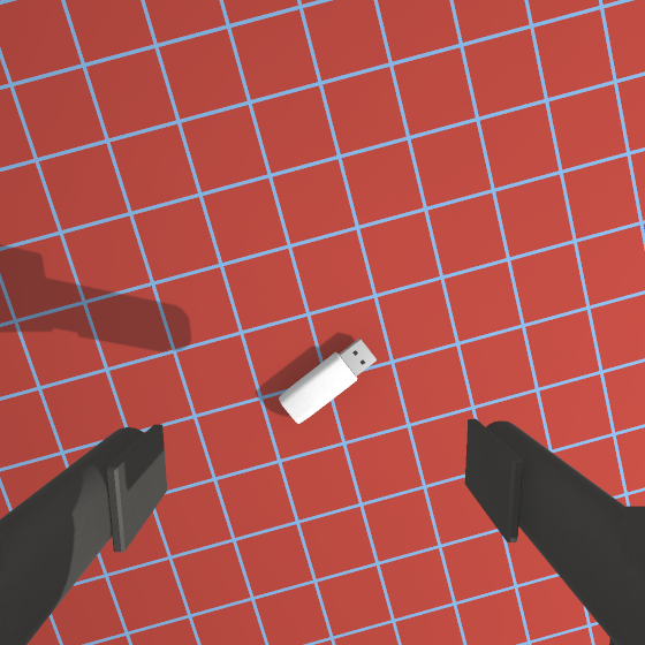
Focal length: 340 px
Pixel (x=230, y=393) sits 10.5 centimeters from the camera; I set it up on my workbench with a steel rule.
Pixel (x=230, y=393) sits 10.5 centimeters from the camera.
